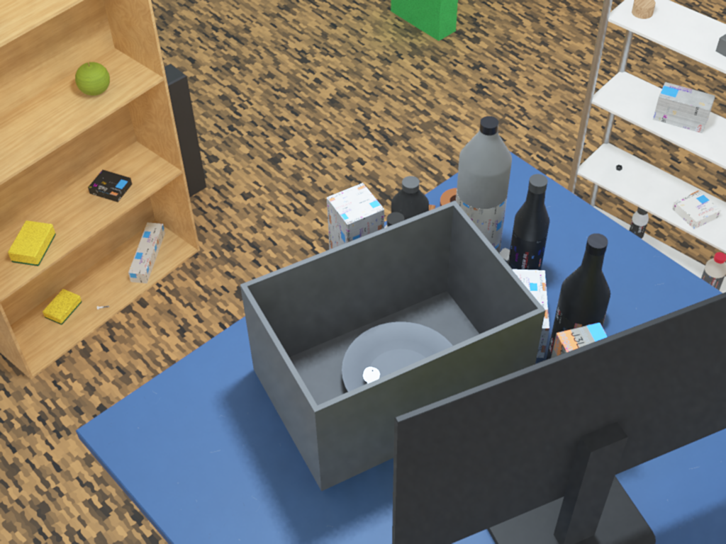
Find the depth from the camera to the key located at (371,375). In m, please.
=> 1.69 m
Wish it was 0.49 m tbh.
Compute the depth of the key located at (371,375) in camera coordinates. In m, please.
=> 1.69 m
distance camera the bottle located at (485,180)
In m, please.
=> 1.7 m
